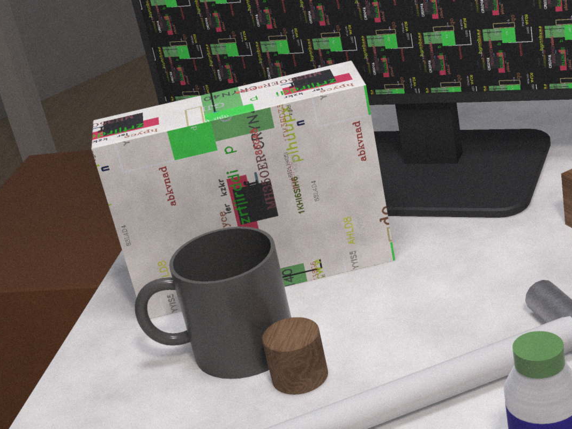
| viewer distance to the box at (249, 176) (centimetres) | 89.8 |
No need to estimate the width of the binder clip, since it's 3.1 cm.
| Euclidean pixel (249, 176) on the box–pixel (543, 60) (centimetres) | 29.6 |
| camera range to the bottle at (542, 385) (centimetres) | 63.9 |
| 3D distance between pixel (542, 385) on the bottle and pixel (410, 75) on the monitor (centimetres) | 45.9 |
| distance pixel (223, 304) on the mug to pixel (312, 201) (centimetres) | 14.8 |
